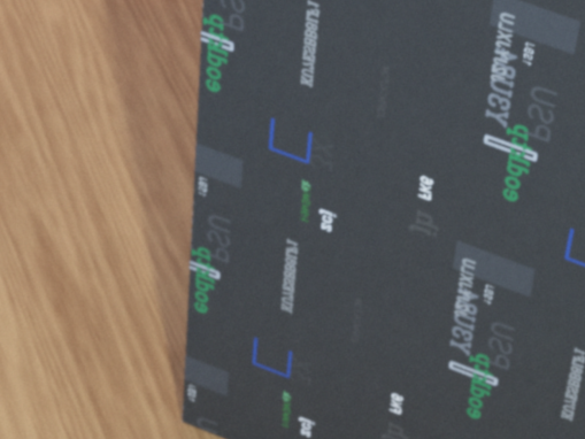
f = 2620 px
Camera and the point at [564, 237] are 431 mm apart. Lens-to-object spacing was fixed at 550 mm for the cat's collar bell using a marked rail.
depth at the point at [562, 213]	428 mm.
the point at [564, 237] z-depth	431 mm.
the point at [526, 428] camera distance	465 mm.
